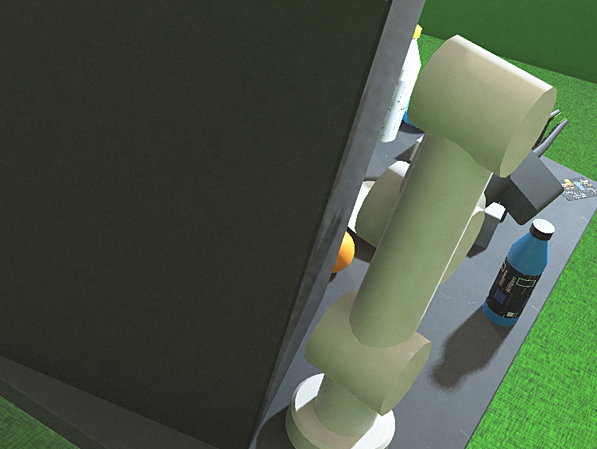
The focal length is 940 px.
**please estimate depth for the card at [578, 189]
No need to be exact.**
~163 cm

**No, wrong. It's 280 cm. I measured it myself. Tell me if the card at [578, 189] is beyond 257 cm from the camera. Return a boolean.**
True

